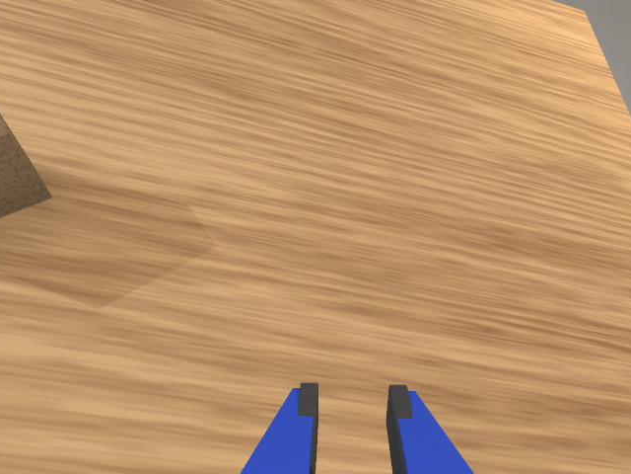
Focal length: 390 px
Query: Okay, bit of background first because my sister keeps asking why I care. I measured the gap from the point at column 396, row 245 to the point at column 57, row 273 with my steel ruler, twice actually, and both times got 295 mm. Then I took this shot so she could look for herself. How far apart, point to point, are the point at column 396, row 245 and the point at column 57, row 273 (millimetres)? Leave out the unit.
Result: 295
